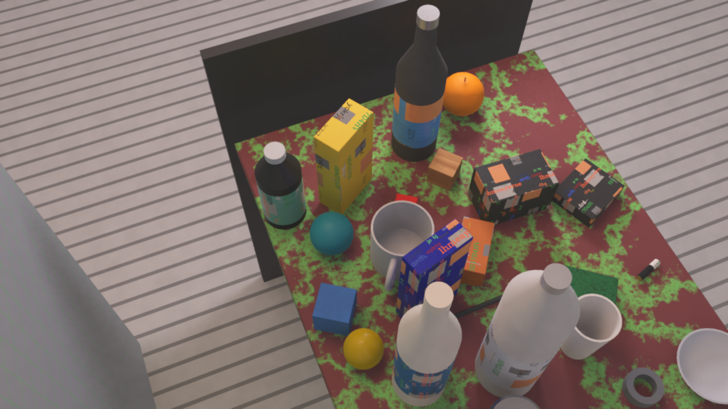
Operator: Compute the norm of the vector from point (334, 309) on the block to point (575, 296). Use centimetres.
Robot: 34.6 cm
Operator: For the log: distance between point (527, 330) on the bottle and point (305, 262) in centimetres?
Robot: 41.3 cm
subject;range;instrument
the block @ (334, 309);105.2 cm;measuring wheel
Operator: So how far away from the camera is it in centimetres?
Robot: 105.2 cm
